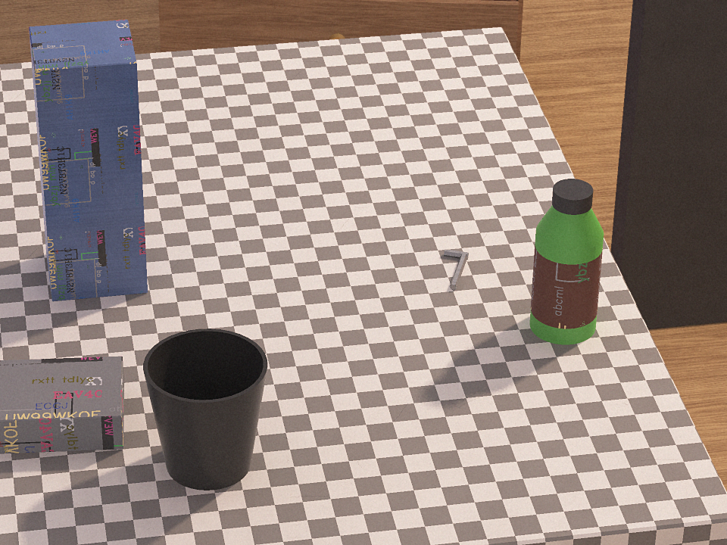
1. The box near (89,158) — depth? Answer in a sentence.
I'd estimate 1.73 m.
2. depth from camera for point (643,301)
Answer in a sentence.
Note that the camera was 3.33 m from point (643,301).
That's 3.33 m.
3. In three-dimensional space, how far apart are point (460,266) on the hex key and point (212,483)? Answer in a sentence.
It comes to 0.33 m.
